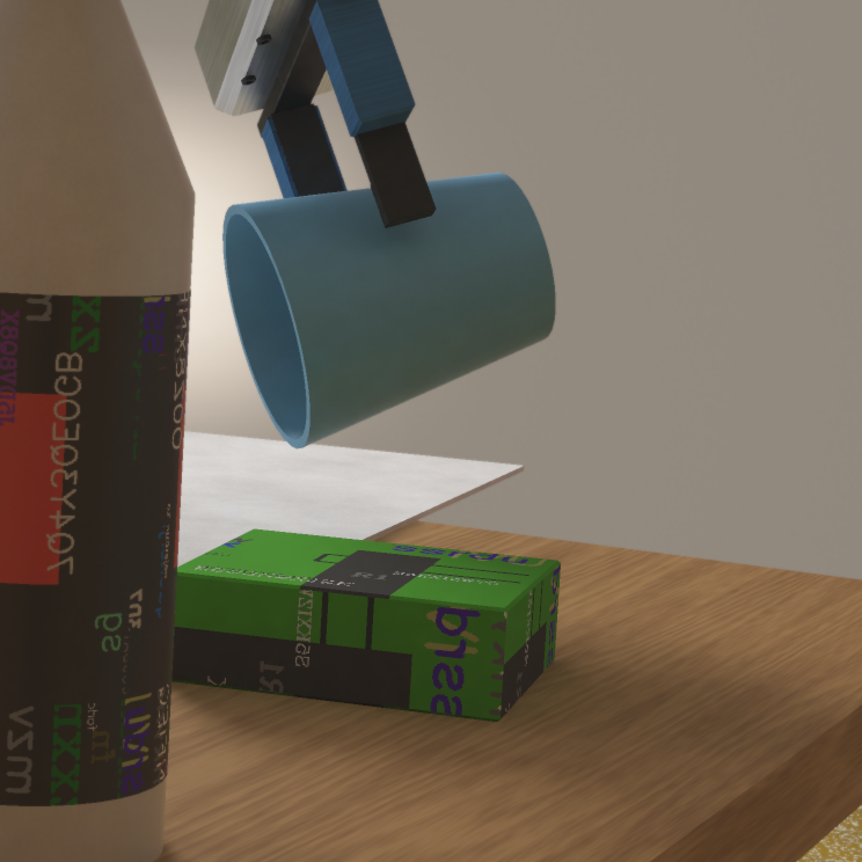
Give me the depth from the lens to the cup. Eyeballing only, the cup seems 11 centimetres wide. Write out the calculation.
True span ≈ 6.6 cm
Edges: (363, 189), (422, 393)
Apparent span = √((422 - 363)² + (393 - 189)²) = 212 px
Focal length ≈ 2520 px
Distance = focal length · true span / apparent span = 2520 · 6.6 / 212 = 78.5 cm
